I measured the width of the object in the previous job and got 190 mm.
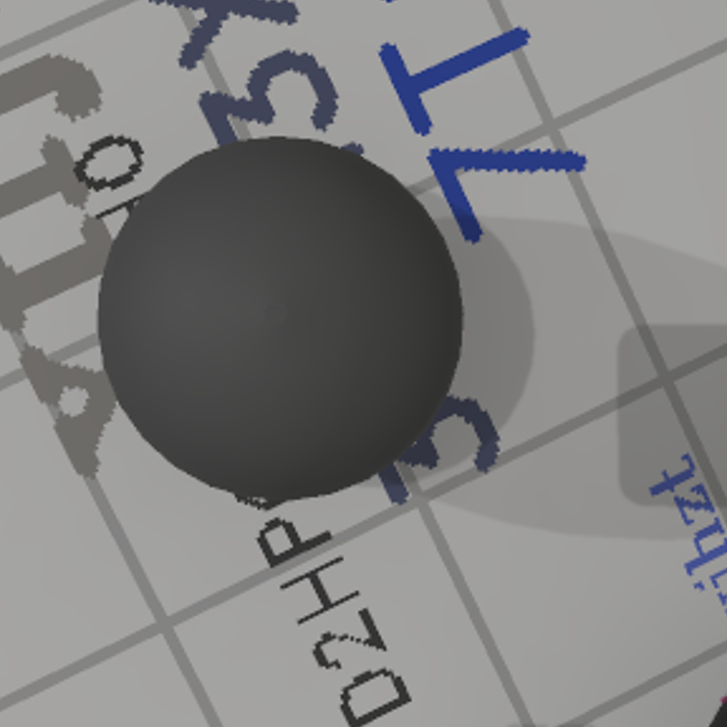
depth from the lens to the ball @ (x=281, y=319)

The distance from the camera to the ball @ (x=281, y=319) is 101 mm.

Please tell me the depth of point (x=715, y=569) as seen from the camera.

Point (x=715, y=569) has a depth from the camera of 144 mm.

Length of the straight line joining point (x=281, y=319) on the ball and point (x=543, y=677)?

The Euclidean distance from point (x=281, y=319) on the ball to point (x=543, y=677) measures 70 mm.

